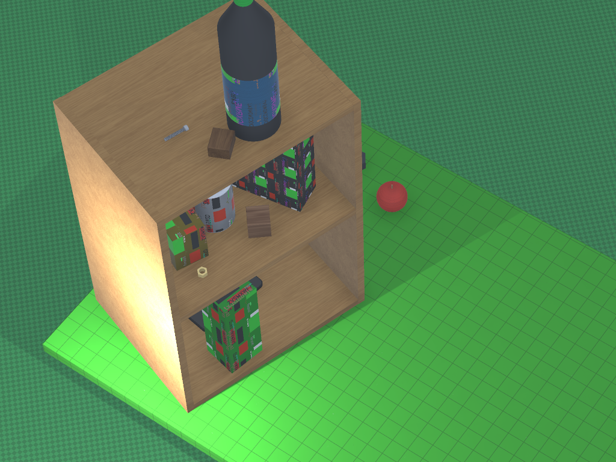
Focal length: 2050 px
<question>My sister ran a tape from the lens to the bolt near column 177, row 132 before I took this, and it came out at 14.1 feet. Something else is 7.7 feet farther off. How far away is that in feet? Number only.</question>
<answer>21.8</answer>
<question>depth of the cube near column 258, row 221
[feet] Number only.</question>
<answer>15</answer>
